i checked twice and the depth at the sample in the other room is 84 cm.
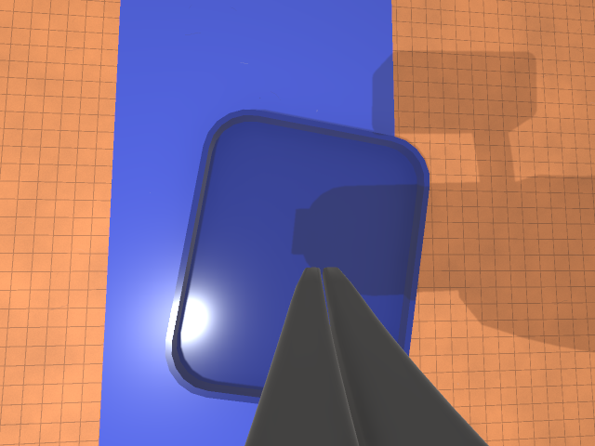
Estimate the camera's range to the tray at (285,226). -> 23.3 cm
